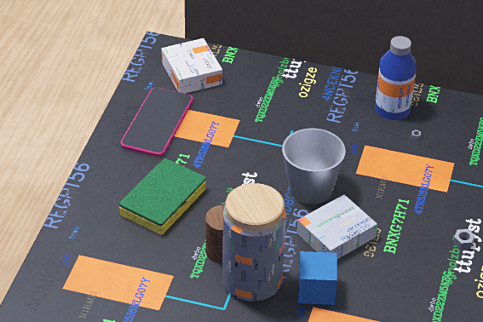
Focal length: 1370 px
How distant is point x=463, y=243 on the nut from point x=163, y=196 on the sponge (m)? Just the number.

0.43

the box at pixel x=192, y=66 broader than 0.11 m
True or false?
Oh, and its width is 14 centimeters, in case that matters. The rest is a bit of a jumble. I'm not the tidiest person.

True

